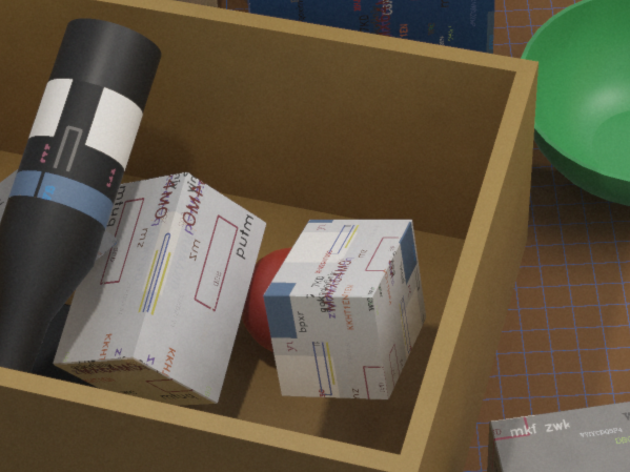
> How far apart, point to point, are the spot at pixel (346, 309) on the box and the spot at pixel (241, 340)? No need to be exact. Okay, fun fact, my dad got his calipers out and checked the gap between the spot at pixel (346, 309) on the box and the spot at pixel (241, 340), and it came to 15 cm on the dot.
15 cm
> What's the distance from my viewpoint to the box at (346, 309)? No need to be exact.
roughly 84 cm
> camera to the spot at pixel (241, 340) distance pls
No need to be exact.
roughly 98 cm
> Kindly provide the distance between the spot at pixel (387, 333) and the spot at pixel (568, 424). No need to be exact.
roughly 9 cm
